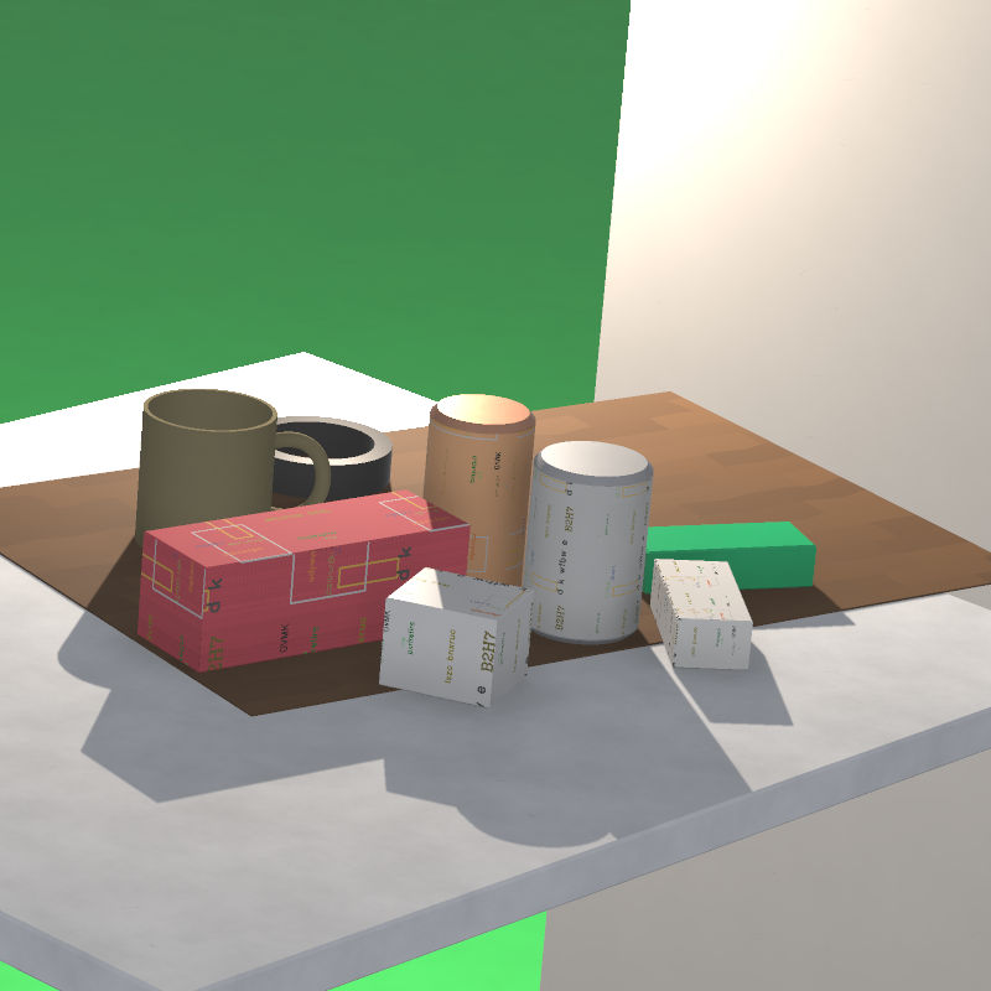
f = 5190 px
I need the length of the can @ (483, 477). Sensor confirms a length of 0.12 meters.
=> The longest visible dimension of the can @ (483, 477) is 0.12 meters.
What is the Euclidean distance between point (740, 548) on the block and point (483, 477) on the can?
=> A straight line from point (740, 548) on the block to point (483, 477) on the can would be 0.21 meters long.
